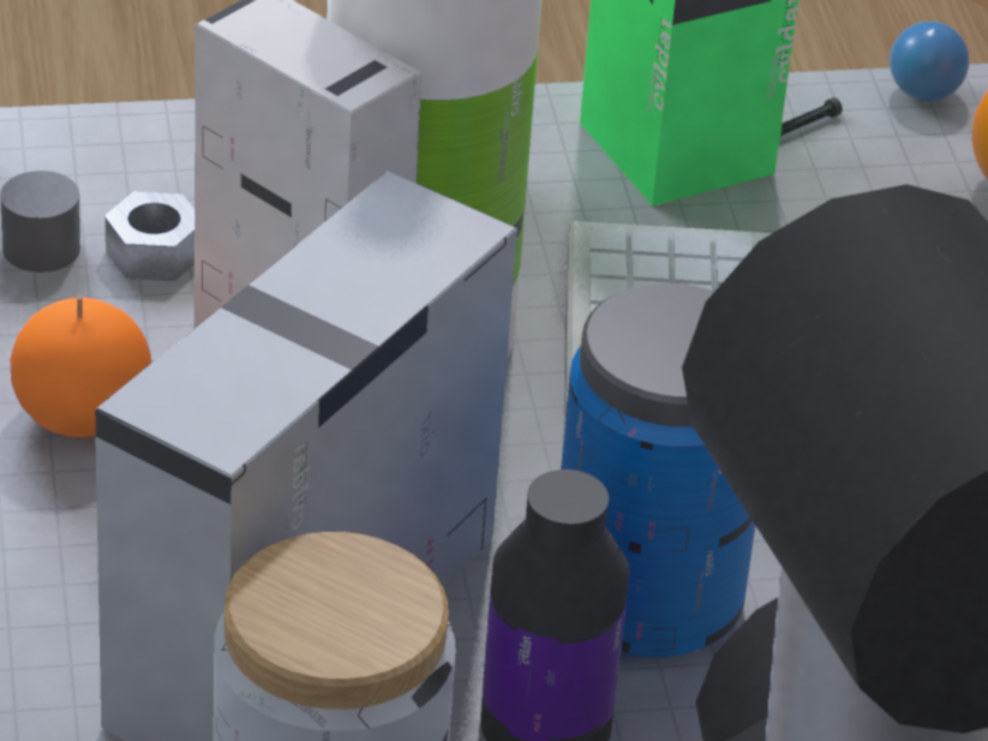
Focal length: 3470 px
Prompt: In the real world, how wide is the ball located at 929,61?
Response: 0.04 meters

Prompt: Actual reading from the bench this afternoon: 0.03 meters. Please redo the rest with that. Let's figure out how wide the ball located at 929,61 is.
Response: 0.03 meters

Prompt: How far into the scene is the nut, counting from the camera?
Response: 1.23 meters

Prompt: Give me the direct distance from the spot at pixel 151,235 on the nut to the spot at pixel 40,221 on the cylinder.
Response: 0.04 meters

